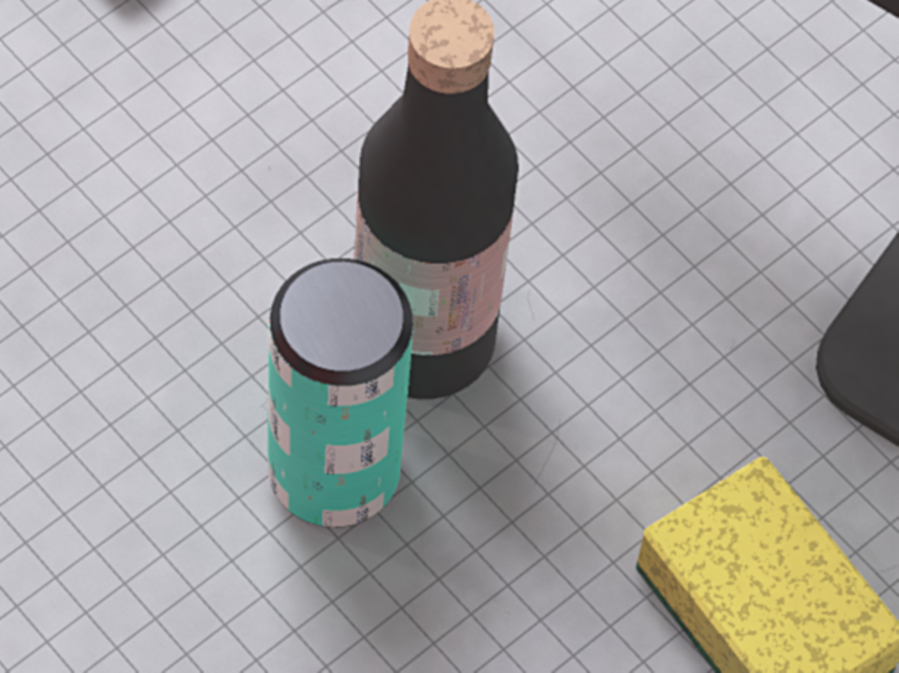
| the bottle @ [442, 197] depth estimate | 1.29 m |
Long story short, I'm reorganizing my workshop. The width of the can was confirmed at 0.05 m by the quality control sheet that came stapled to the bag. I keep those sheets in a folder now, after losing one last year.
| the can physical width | 0.05 m |
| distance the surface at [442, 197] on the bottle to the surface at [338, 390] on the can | 0.08 m |
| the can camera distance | 1.24 m |
